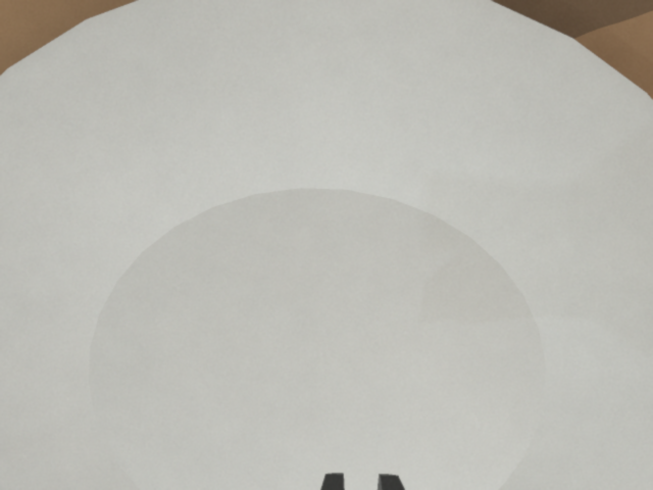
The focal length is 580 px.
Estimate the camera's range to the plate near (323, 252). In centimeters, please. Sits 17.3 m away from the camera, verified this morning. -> 17.3 m can't be right. It looks like about 17.3 centimetres.
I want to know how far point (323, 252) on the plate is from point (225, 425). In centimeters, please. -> I'd say 7.3 centimetres.
